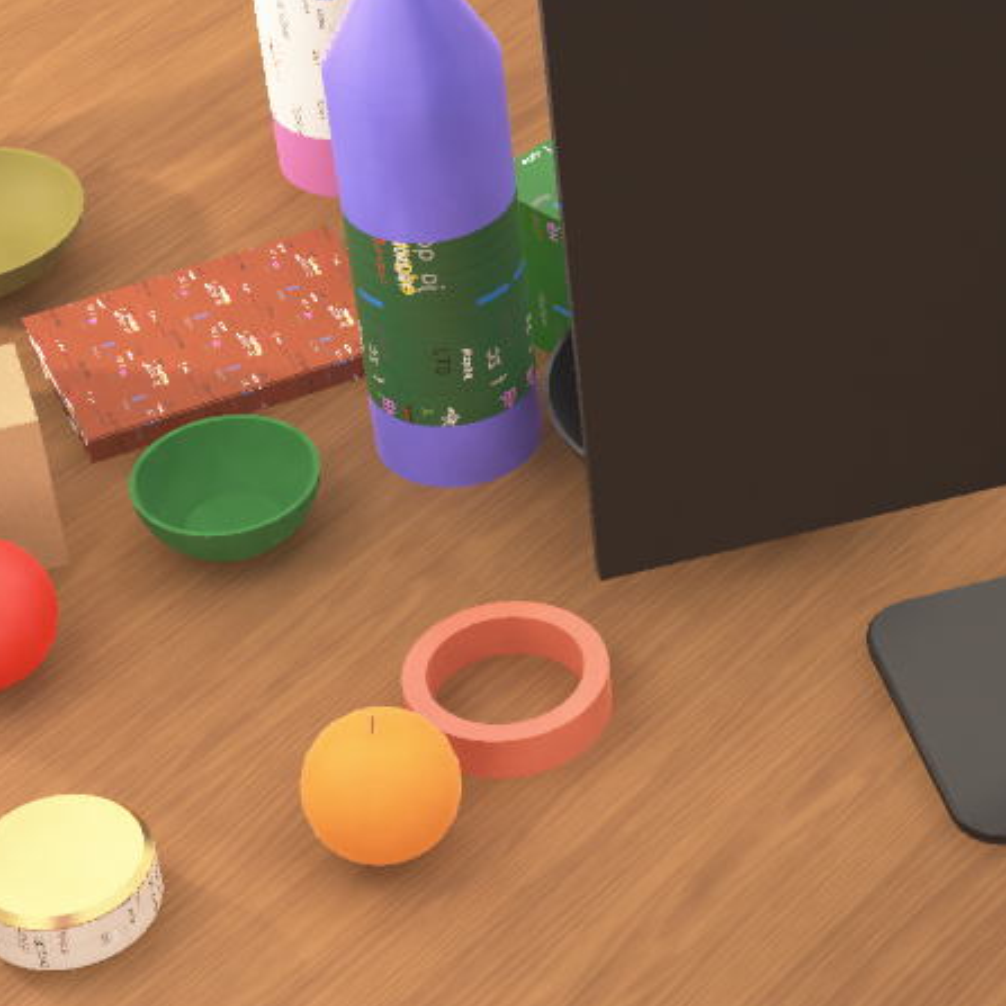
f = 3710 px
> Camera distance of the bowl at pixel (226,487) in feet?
6.3ft
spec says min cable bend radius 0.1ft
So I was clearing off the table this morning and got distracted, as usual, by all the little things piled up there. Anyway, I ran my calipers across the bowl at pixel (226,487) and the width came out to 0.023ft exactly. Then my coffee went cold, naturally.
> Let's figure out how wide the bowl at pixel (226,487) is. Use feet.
About 0.3ft, going by the photo. Is 0.023ft a typo?
